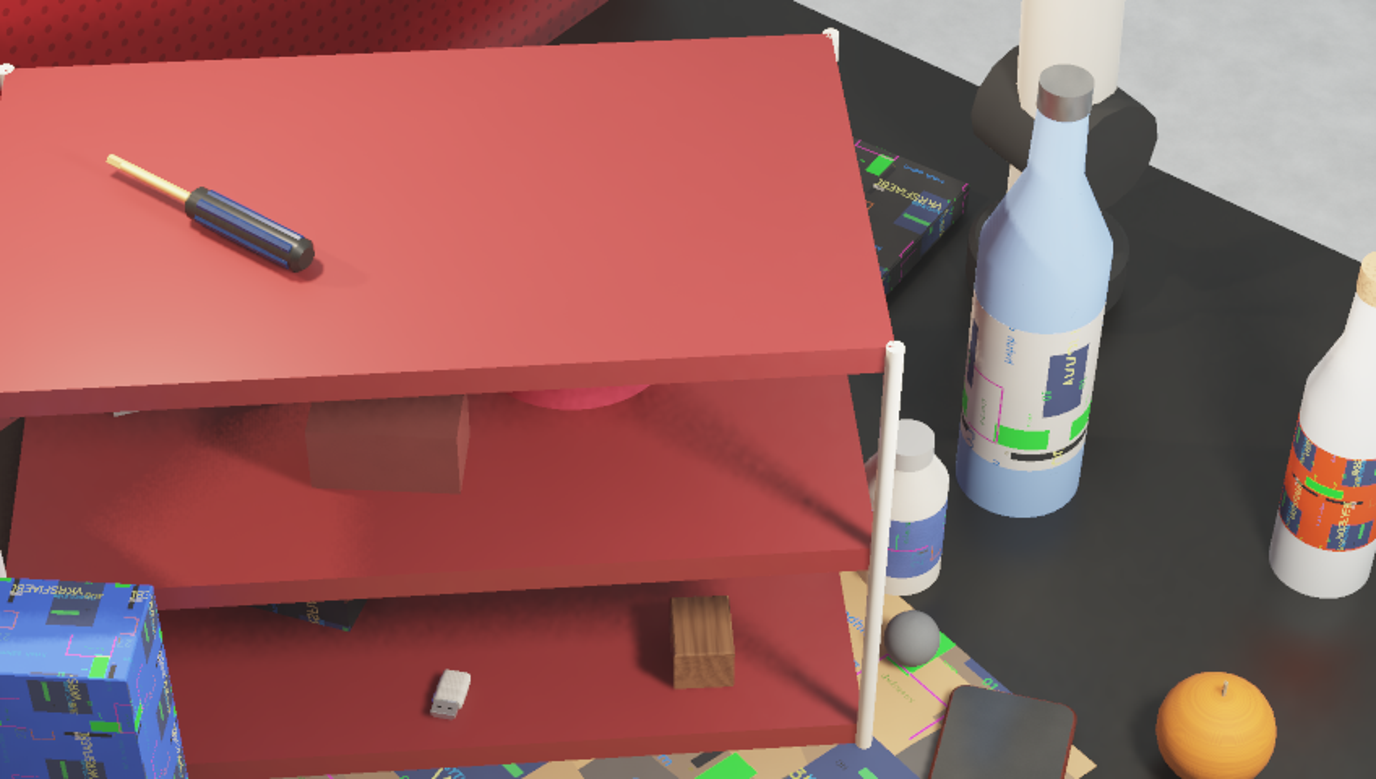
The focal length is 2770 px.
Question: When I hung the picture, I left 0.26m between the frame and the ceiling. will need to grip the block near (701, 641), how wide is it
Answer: 0.03m.

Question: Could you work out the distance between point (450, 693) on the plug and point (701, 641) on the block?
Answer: 0.14m.

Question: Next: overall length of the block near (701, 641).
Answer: 0.05m.

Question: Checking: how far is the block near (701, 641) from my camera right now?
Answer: 1.54m.

